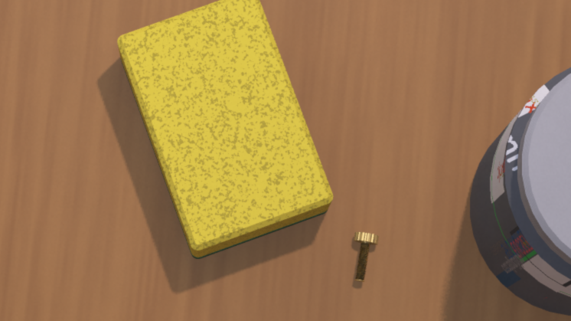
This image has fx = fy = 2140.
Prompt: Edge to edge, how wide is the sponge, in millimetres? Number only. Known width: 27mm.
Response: 27

